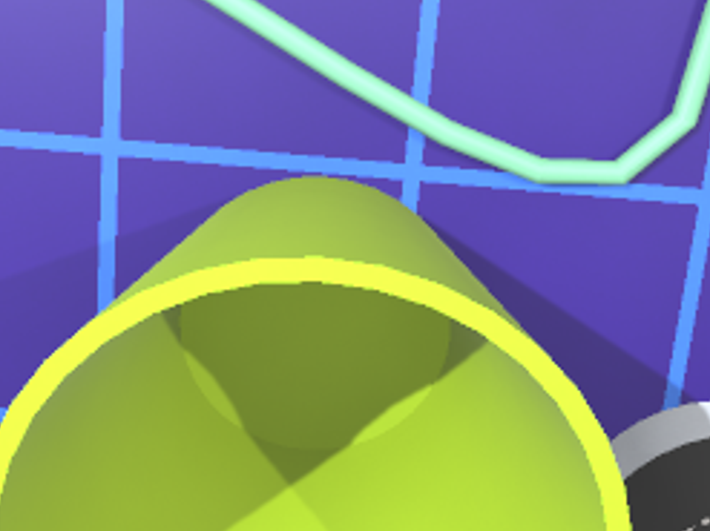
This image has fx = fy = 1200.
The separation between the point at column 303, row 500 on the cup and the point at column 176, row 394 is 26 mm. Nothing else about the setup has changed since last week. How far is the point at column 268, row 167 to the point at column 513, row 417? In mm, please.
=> 58 mm
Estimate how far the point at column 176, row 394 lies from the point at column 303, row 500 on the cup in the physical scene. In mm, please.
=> 26 mm
